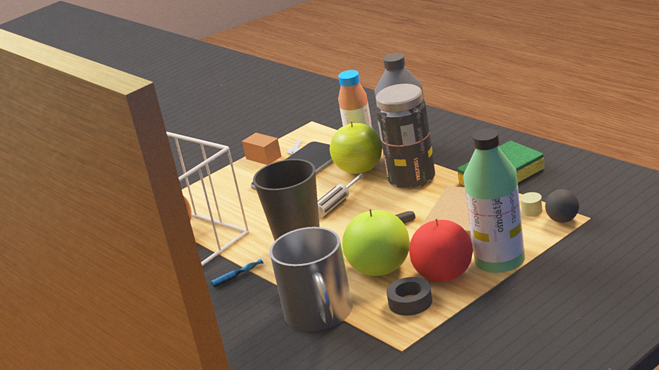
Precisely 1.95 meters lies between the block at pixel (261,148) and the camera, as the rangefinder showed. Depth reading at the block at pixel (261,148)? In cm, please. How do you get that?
Depth ~ 195.0 cm, as given
No estimate is needed, so the answer is 195.0 cm.
